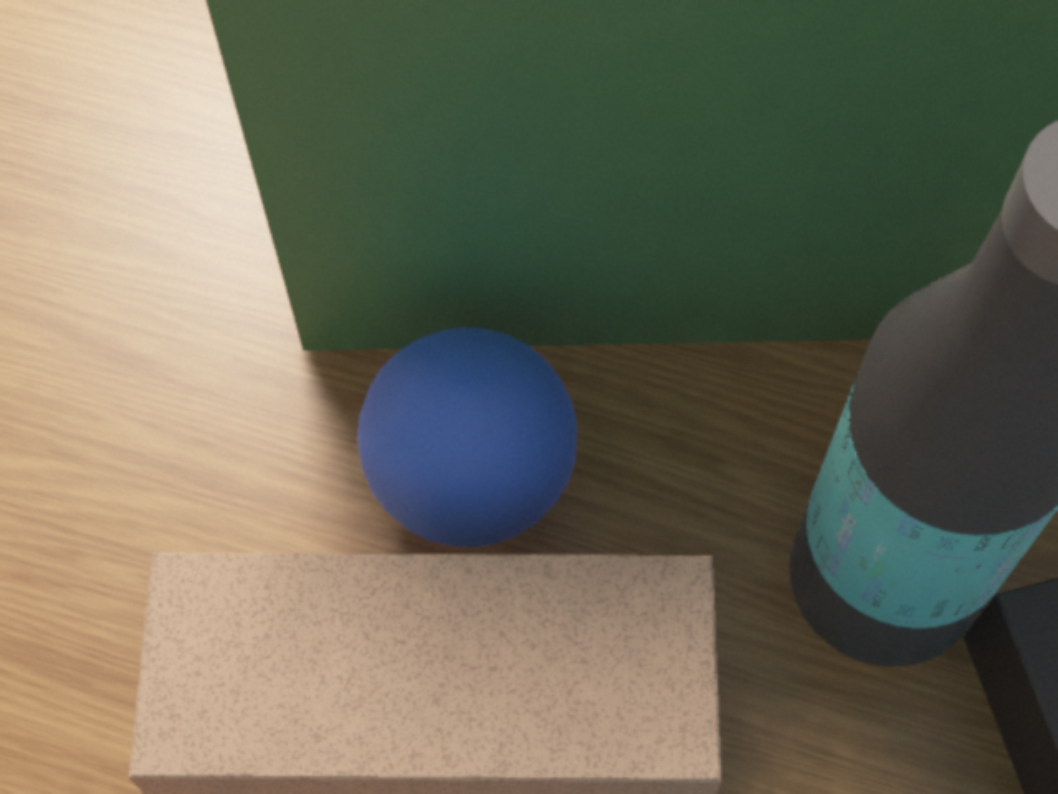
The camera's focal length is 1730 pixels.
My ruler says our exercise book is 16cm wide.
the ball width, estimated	6.4cm
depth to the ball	49.4cm
